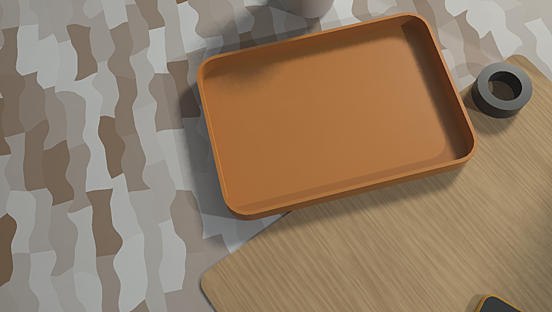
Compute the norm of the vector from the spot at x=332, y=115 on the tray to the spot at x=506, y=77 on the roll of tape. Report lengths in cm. My estimate is 17.3 centimeters.
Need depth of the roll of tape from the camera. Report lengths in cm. The camera is 52.9 centimeters from the roll of tape.
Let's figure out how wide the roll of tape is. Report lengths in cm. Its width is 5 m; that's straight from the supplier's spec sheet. Roughly 5 centimeters. The 5 m figure must have the wrong number or unit.
